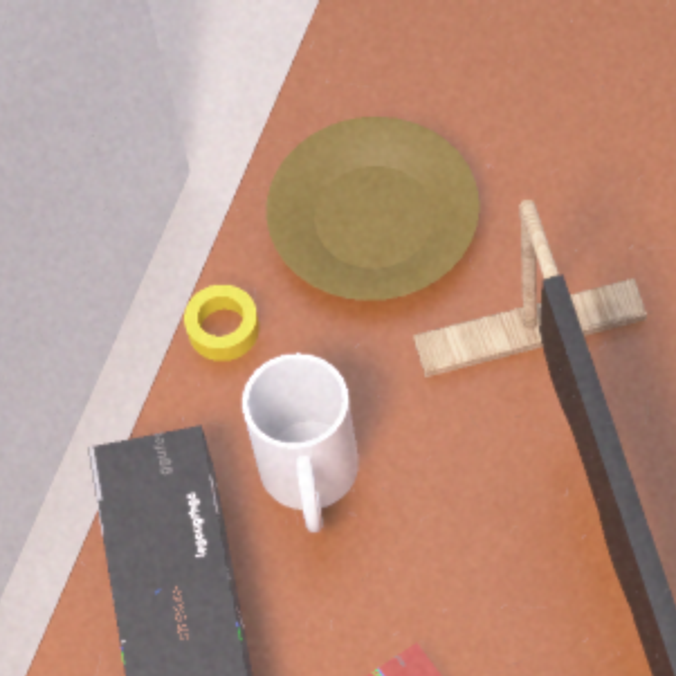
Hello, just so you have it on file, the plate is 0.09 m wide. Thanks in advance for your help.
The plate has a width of 0.09 m.
